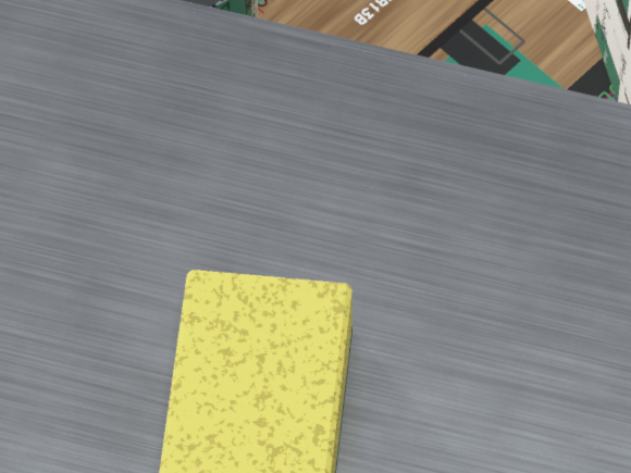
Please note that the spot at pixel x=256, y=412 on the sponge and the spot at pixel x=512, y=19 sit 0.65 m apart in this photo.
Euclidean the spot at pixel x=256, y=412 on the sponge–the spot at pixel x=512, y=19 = 0.65 m.
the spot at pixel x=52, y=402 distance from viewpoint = 1.7 m.
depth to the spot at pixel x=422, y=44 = 2.24 m.
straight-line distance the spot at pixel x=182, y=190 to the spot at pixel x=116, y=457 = 0.14 m.
